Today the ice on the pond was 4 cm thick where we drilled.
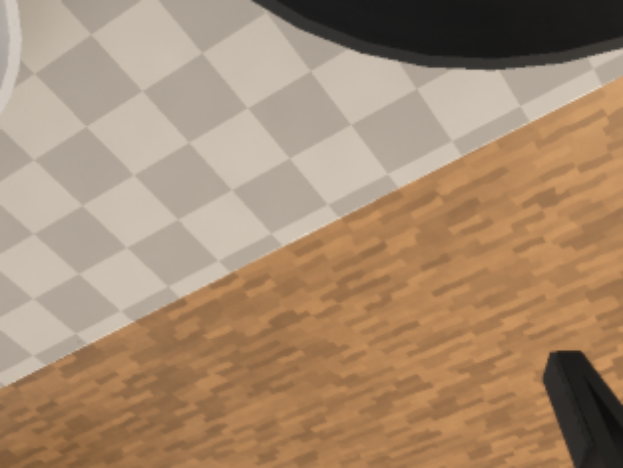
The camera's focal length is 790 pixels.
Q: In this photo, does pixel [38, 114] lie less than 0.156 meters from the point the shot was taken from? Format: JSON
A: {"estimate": false}
